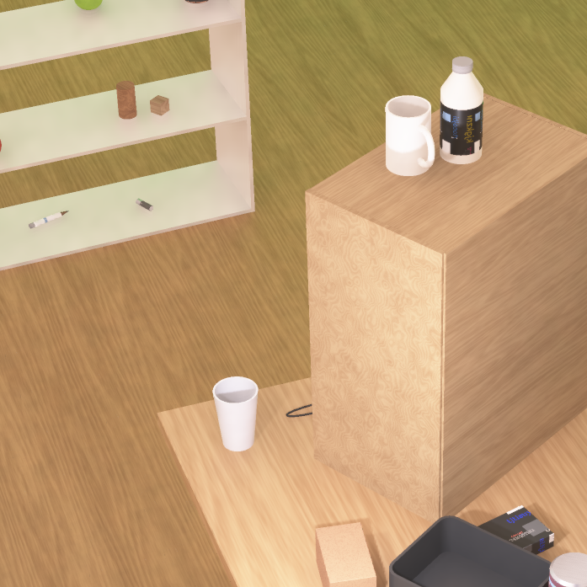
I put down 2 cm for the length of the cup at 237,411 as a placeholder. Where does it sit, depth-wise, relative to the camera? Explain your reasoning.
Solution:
True size ≈ 11.8 cm
Opposite edges: (235, 376), (235, 450)
Size in pixels = 450 - 376 = 74 px
Focal length ≈ 2090 px
Distance from the camera = focal length * true size / size in pixels = 2090 * 11.8 / 74 = 333.3 cm
